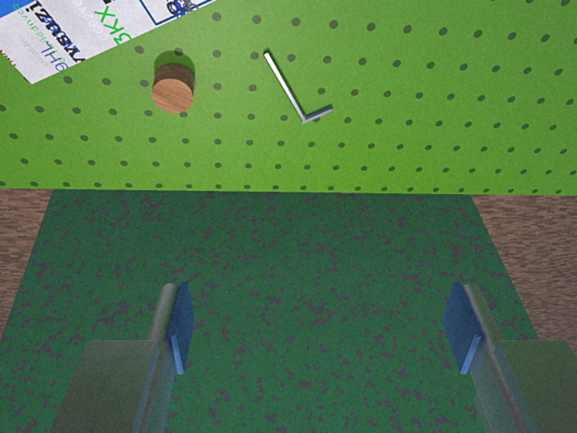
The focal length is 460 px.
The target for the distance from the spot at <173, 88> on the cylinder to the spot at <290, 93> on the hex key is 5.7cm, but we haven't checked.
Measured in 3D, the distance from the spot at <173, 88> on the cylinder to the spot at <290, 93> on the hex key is 9.4cm.
